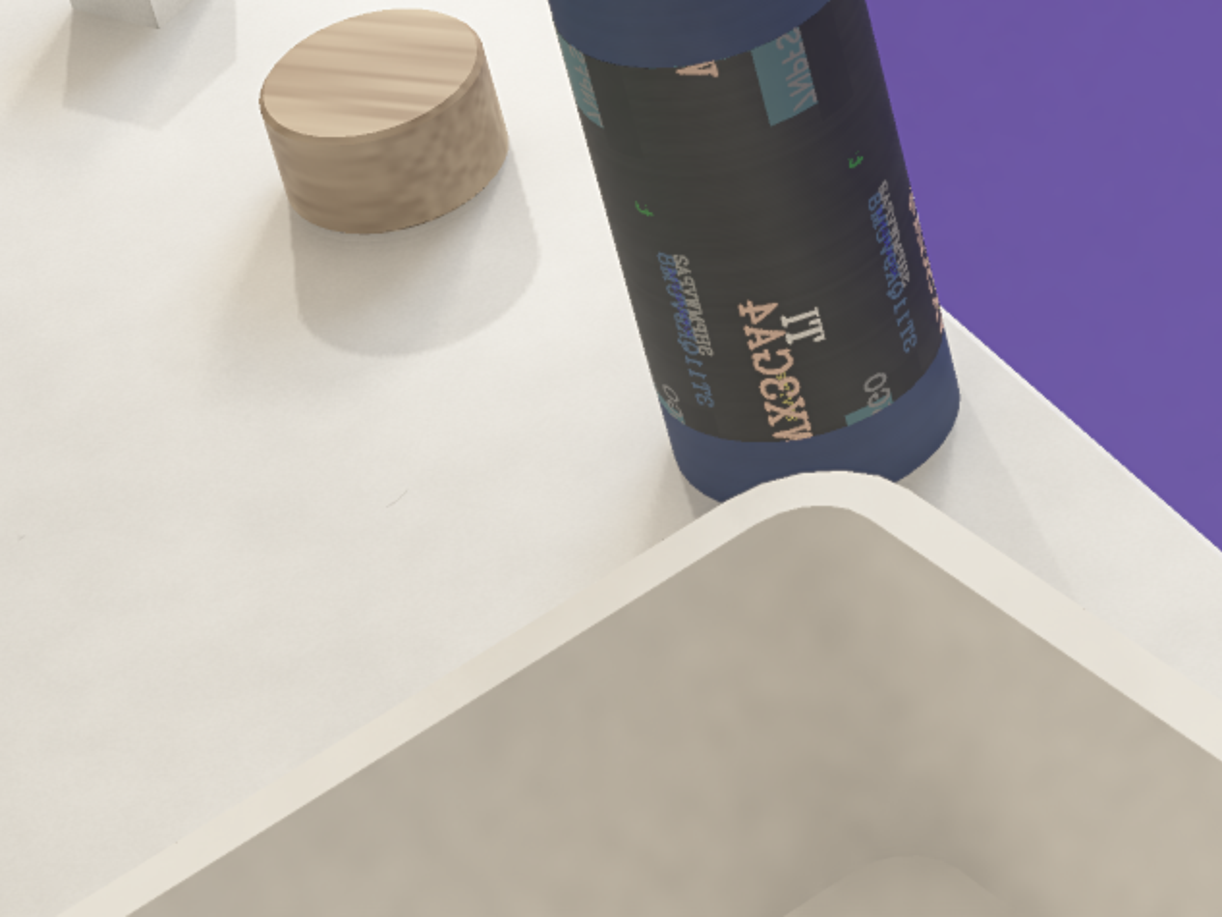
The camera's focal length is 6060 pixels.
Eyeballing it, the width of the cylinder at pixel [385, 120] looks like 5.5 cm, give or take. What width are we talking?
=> 4.1 cm.
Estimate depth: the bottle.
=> 94.6 cm.
